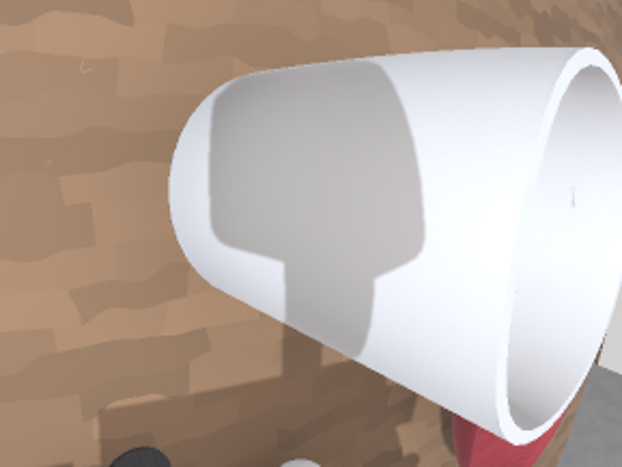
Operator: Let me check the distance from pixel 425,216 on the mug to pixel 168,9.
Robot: About 9.8 centimetres.
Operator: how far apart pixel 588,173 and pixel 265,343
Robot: I'd say 11.7 centimetres.
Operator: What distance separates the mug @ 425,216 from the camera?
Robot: 7.5 centimetres.
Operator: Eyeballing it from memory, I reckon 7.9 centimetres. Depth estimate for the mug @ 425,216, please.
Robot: 7.5 centimetres.
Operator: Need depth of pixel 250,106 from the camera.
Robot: It's roughly 11.9 centimetres from the lens.
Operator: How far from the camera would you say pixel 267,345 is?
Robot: About 17.3 centimetres from the camera.
